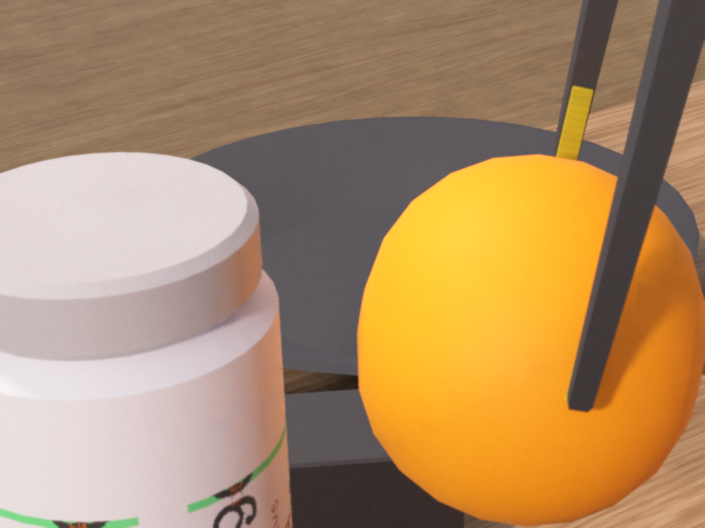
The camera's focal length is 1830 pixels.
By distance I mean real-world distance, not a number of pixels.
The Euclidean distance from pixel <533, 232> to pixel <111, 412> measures 0.087 metres.
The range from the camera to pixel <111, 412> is 0.312 metres.
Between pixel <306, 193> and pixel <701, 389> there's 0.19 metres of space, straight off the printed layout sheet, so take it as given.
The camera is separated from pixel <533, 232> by 0.368 metres.
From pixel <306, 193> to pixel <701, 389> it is 0.19 metres.
